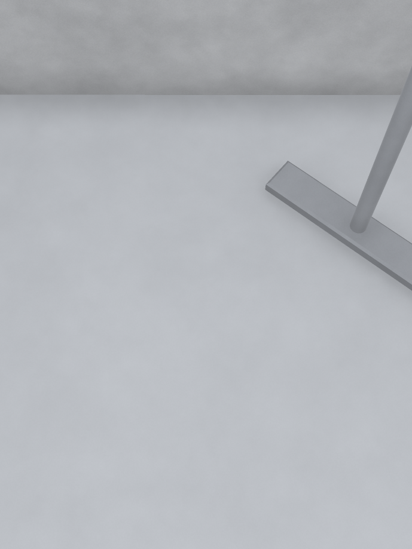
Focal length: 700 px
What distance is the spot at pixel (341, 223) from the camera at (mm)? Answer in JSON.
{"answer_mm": 548}

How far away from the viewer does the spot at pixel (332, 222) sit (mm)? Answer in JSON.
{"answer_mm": 548}

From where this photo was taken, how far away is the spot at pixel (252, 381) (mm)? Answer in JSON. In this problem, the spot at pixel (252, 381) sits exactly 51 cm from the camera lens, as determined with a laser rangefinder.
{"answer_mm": 510}

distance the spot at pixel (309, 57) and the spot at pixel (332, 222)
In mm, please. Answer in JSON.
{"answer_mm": 142}

